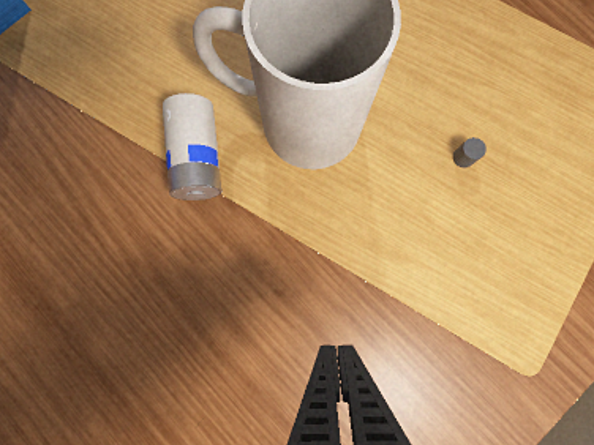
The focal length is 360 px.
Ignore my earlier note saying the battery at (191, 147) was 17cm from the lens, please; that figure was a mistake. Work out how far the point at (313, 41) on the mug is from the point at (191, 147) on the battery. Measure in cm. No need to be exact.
~10cm.
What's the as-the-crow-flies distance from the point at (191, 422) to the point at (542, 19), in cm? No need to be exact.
~38cm.
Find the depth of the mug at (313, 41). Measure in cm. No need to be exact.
~23cm.
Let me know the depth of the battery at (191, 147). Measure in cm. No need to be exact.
~22cm.
